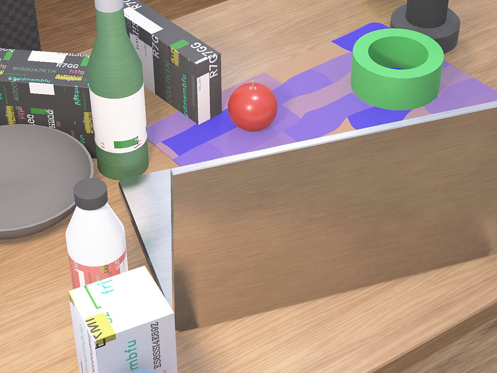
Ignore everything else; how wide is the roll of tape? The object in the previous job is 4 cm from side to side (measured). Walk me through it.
Depth ≈ 140.1 cm
Endpoints: (352, 63), (441, 74)
Size in pixels = √((441 − 352)² + (74 − 63)²) = 90 px
Focal length ≈ 1130 px
Physical size = depth × size in pixels ÷ focal length = 140.1 × 90 ÷ 1130 = 11.2 cm
